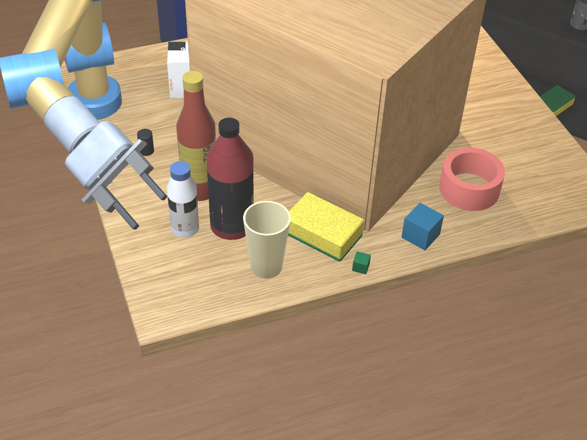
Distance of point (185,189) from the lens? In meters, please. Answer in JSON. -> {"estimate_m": 1.43}
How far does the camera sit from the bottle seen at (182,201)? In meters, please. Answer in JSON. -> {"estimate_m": 1.44}
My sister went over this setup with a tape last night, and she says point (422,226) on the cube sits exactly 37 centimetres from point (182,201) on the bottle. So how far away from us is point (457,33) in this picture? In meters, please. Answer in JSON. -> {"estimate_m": 1.44}
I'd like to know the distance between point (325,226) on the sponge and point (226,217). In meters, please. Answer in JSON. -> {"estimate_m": 0.15}
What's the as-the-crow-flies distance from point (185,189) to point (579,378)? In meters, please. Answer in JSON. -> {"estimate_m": 1.33}
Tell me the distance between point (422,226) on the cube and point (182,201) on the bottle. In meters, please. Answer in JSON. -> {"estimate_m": 0.37}
